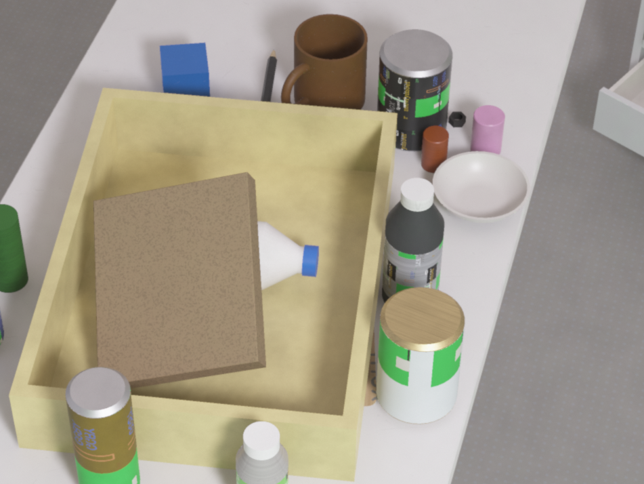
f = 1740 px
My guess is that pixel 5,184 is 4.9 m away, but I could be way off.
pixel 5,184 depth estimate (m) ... 3.02
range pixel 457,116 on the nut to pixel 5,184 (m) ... 1.36
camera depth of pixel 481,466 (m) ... 2.62
